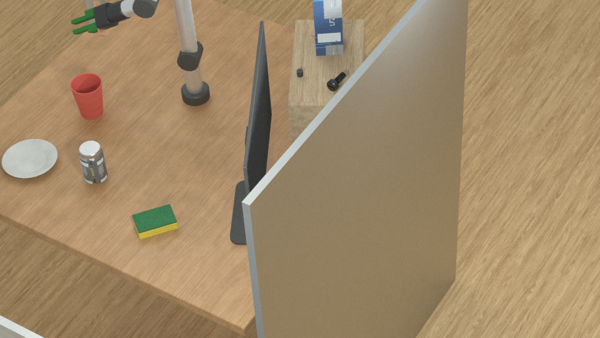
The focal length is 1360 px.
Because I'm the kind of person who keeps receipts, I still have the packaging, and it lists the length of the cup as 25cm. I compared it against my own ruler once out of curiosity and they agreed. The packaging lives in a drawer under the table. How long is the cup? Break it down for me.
Physical span ~ 25.0 cm, as given
No estimate is needed, so the answer is 25.0 cm.
